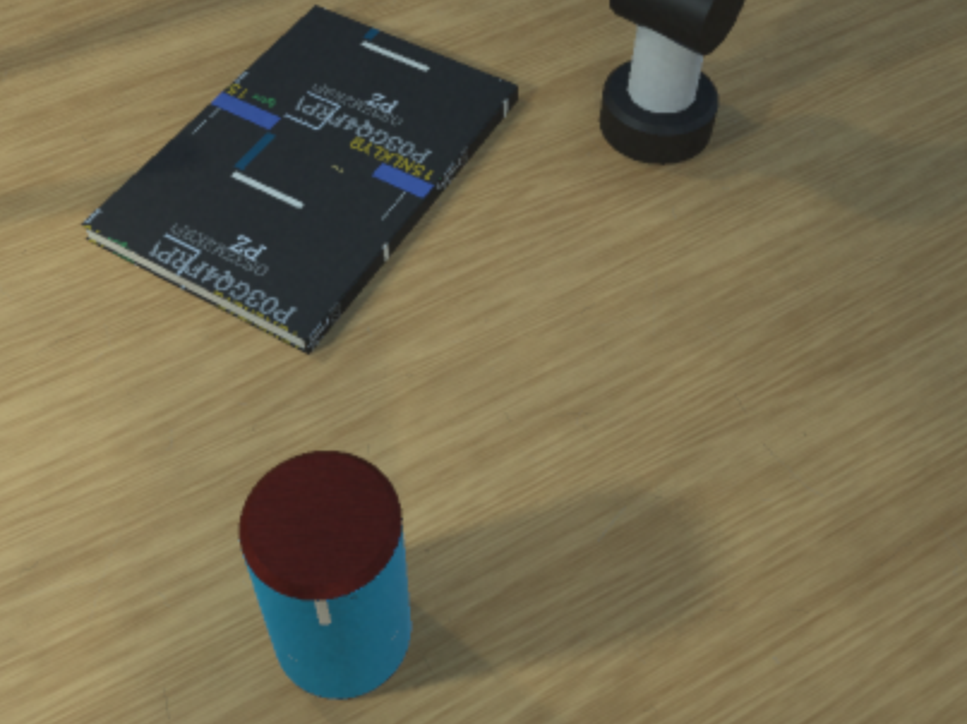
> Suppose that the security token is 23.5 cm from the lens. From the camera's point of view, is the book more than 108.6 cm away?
No.
